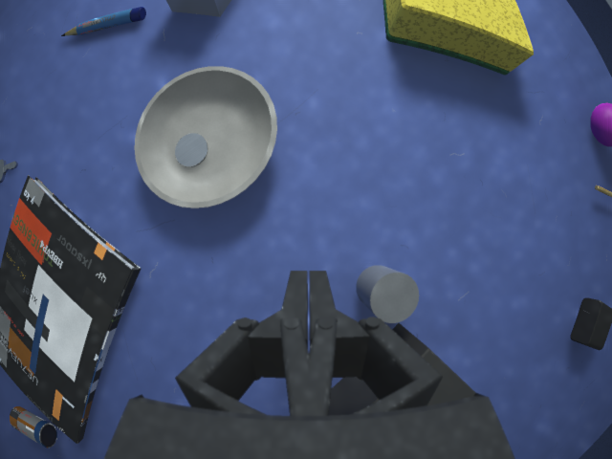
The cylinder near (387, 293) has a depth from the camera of 0.129 m.
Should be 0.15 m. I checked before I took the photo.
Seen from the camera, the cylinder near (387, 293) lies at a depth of 0.15 m.
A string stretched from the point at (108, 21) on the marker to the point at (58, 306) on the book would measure 0.253 m.
